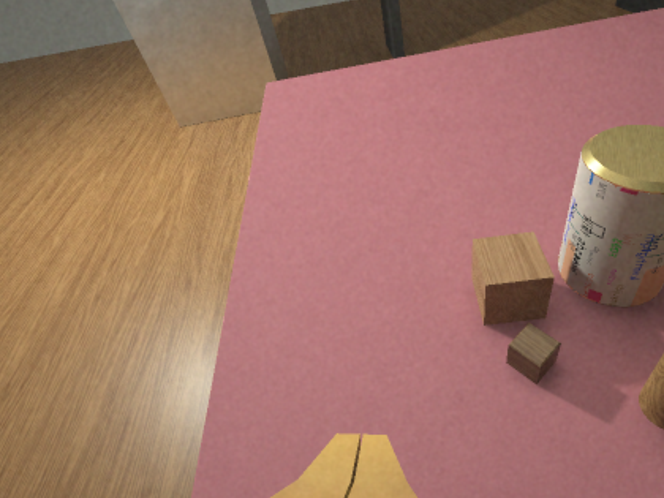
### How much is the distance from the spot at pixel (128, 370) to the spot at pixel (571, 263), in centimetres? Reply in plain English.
Roughly 123.3 centimetres.

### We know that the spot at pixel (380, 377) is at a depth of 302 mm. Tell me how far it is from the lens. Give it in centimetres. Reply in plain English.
It's 30.2 centimetres.

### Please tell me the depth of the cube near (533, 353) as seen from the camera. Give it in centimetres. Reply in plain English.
That's 25.6 centimetres.

